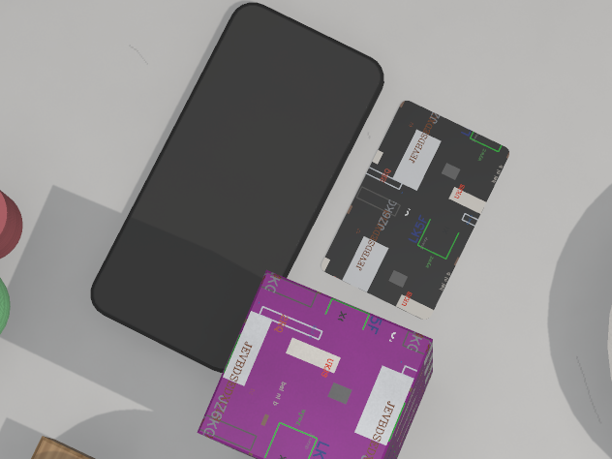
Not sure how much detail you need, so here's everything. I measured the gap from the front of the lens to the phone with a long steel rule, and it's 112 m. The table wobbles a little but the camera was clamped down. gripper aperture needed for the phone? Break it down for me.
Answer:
112 m can't be right, so I'll go by the picture.
Depth ≈ 112.0 cm
Edges: (162, 147), (312, 225)
Apparent span = √((312 - 162)² + (225 - 147)²) = 169 px
Focal length ≈ 2520 px
Real span = depth · apparent span / focal length = 112.0 · 169 / 2520 = 7.5 cm
